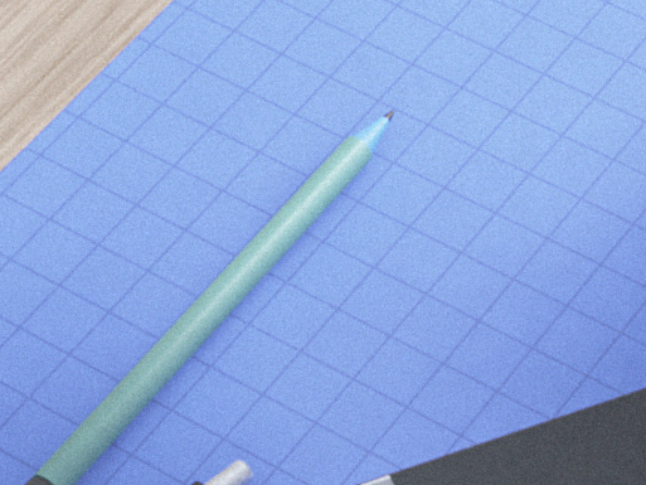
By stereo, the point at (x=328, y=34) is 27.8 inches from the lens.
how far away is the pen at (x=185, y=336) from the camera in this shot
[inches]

25.2

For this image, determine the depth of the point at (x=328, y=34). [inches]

27.8

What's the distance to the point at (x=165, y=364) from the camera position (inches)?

25

